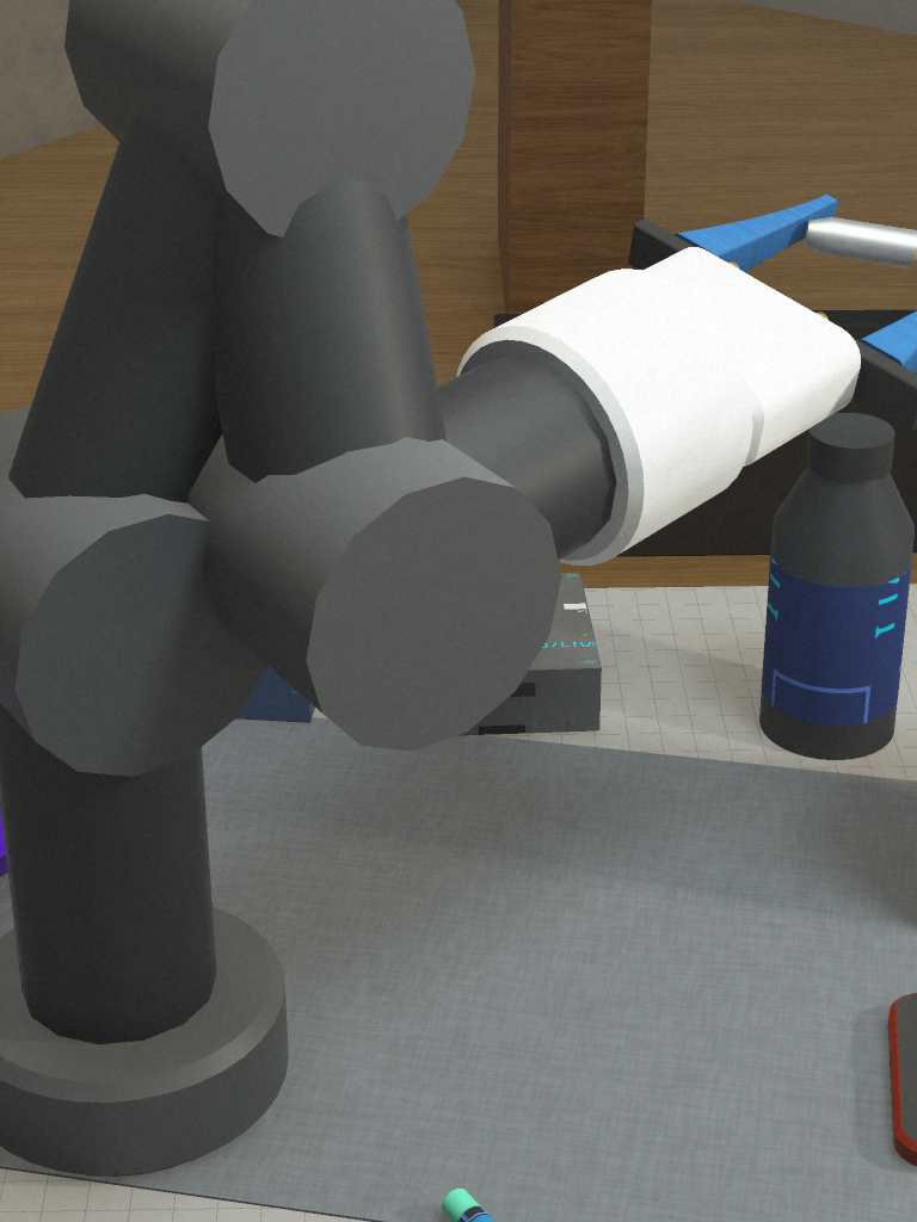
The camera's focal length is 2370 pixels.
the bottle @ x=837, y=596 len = 5 inches
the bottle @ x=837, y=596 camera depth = 32.9 inches
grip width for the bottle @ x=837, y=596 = 1.9 inches
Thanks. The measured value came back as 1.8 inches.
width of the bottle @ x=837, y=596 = 1.8 inches
